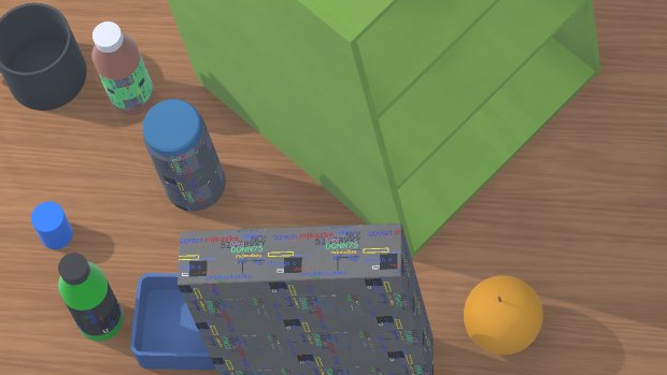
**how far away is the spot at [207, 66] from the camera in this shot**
3.2 meters

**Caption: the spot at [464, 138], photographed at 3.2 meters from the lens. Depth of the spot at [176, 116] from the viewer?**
3.1 meters

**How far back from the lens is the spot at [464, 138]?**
3.2 meters

